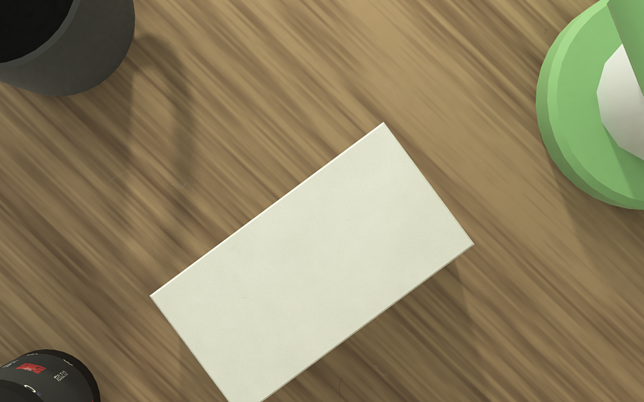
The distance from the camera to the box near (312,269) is 44.2 cm.
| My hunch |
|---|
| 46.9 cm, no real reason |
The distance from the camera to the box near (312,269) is 44.2 cm.
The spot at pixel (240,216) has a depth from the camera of 53.3 cm.
